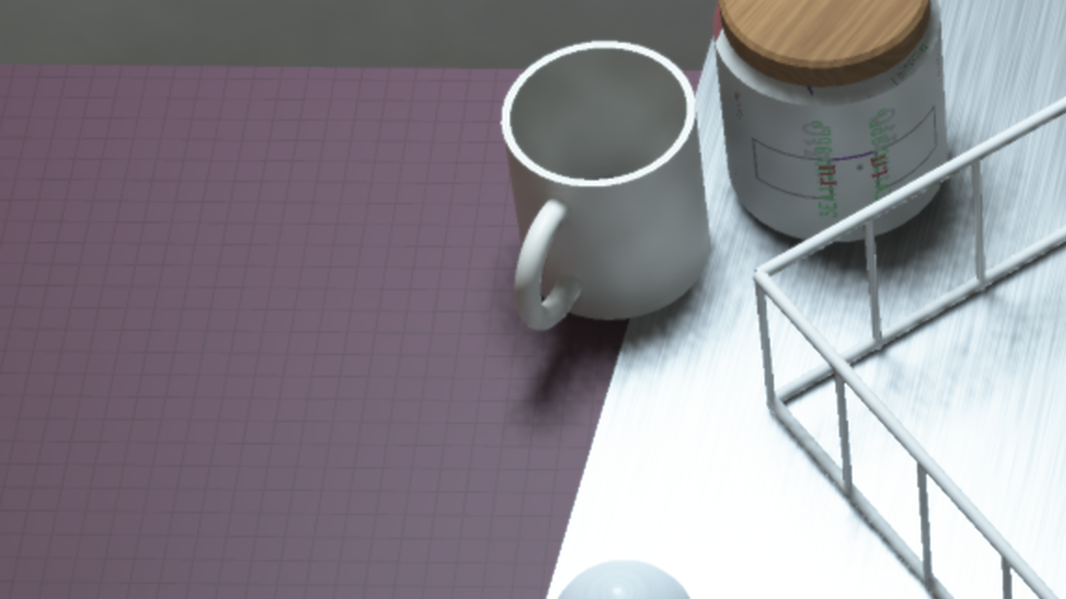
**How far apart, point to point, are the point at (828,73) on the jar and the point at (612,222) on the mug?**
The distance is about 0.1 m.

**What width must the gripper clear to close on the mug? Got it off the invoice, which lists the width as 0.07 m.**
It's 0.07 m.

